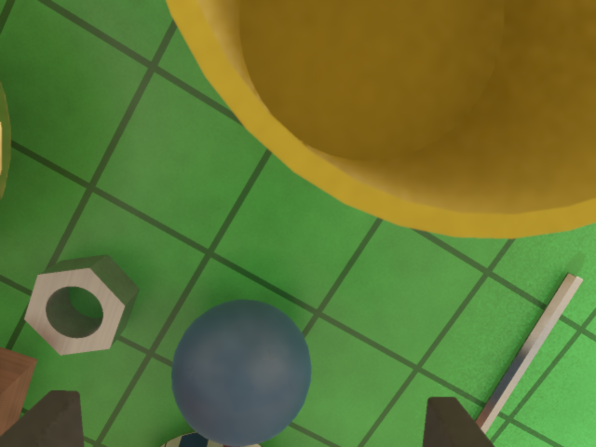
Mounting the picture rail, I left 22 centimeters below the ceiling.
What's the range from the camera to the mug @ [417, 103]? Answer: 12.4 centimeters
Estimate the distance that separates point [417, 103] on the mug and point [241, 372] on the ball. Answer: 8.9 centimeters
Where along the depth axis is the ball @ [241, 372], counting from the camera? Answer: 10.4 centimeters
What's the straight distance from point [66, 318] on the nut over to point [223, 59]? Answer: 11.7 centimeters
